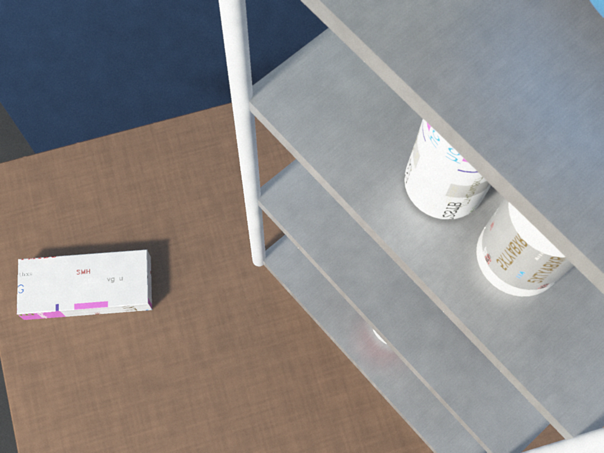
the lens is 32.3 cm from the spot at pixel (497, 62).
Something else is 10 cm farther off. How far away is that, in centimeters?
42.3 cm

